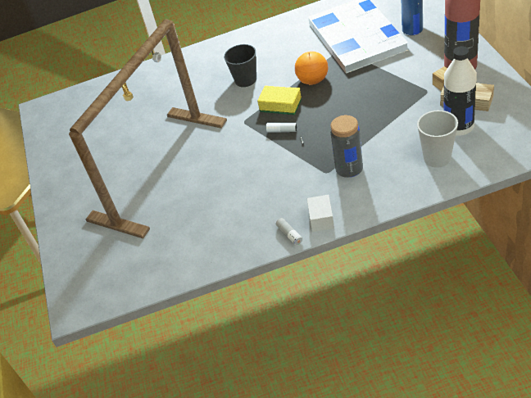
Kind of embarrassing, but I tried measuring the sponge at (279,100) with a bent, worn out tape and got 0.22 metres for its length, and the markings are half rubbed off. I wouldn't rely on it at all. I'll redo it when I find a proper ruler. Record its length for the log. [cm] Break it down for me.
Distance from the camera: about 184.3 cm
Opposite edges: (258, 98), (300, 101)
Apparent size = sqrt((300 - 258)^2 + (101 - 98)^2) = 42 px
Focal length: about 760 px
True size = distance from the camera * apparent size / focal length = 184.3 * 42 / 760 = 10.2 cm
